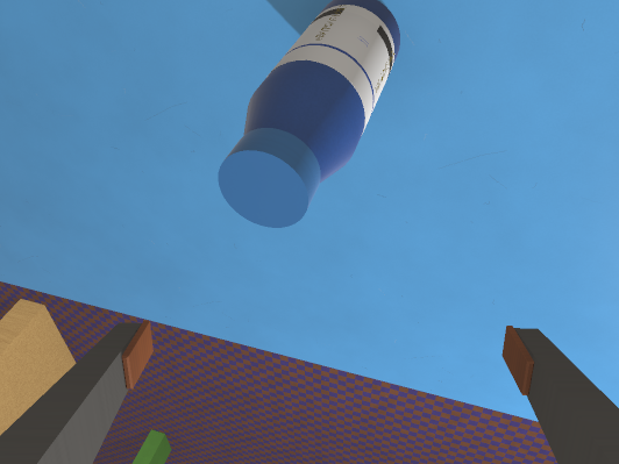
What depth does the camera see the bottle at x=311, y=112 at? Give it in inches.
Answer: The range from the camera to the bottle at x=311, y=112 is 6.6 in.
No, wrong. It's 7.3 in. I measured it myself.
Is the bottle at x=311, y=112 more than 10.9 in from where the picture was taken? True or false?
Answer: false
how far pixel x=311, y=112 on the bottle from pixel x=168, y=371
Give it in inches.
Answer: The Euclidean distance from pixel x=311, y=112 on the bottle to pixel x=168, y=371 measures 107.2 in.
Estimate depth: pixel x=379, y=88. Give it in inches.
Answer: Seen from the camera, pixel x=379, y=88 lies at a depth of 9.1 in.
